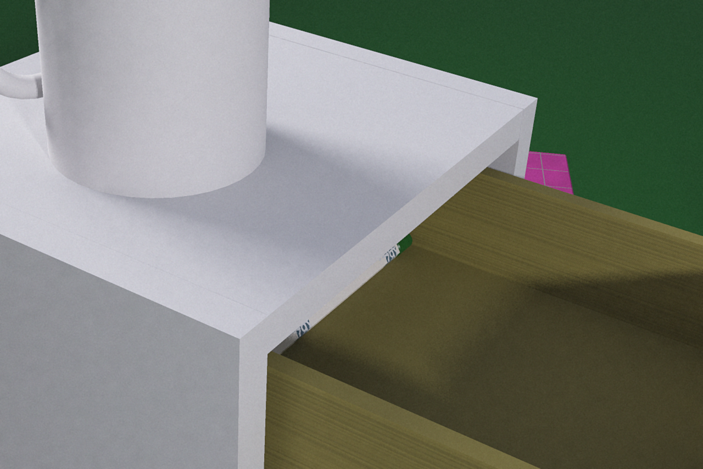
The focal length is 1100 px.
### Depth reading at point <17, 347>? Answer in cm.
Maybe 41.9 cm.

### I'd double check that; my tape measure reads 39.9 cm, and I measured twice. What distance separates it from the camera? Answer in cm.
You said it's 39.9 cm.

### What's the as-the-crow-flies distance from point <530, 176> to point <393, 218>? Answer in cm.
97 cm

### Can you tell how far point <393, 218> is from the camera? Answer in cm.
40.7 cm.

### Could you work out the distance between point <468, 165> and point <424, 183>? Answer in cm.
I get 3.6 cm.

